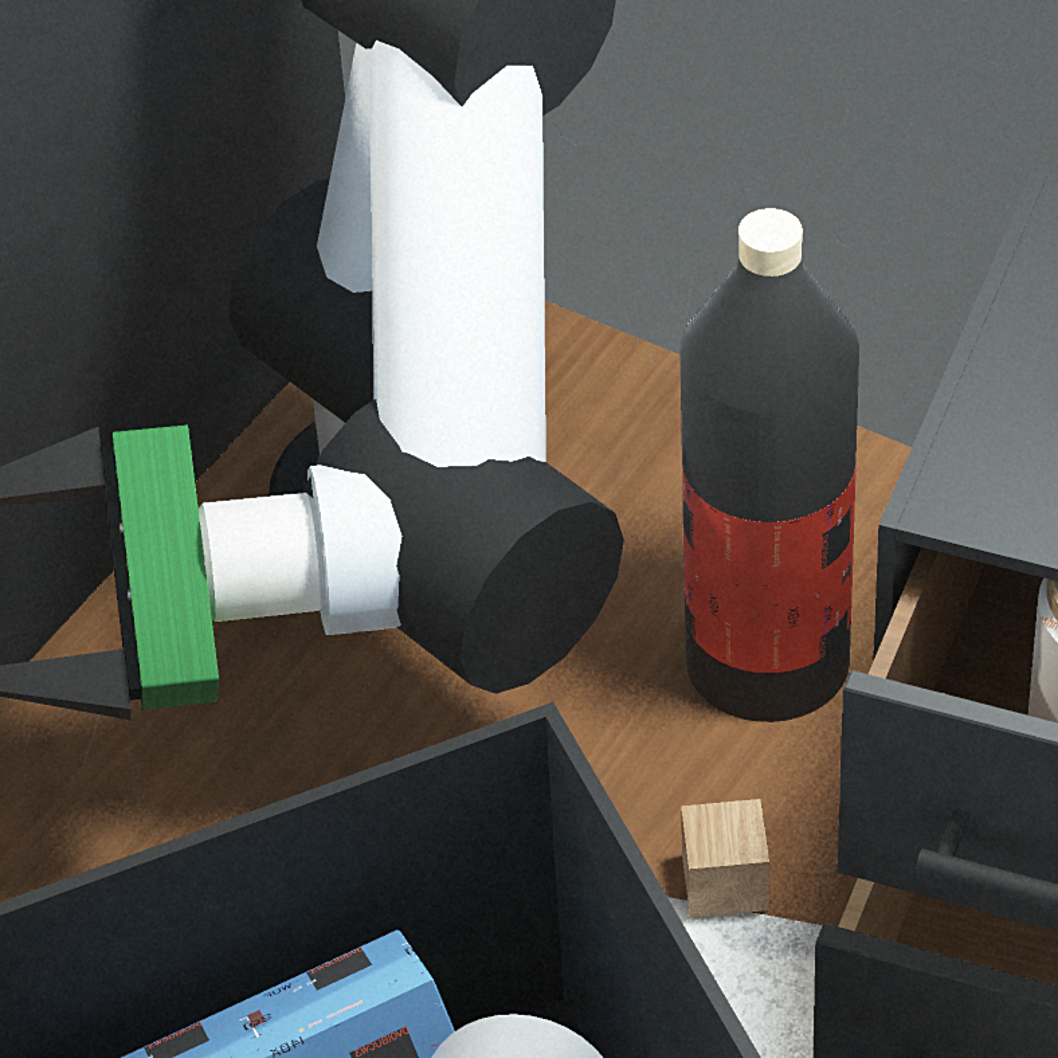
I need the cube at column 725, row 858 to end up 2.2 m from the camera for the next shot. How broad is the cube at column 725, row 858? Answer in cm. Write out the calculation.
Distance ≈ 180.7 cm
Edges: (684, 862), (767, 854)
Size in pixels = sqrt((767 - 684)^2 + (862 - 854)^2) = 83 px
Focal length ≈ 3630 px
Actual size = distance * size in pixels / focal length = 180.7 * 83 / 3630 = 4.1 cm
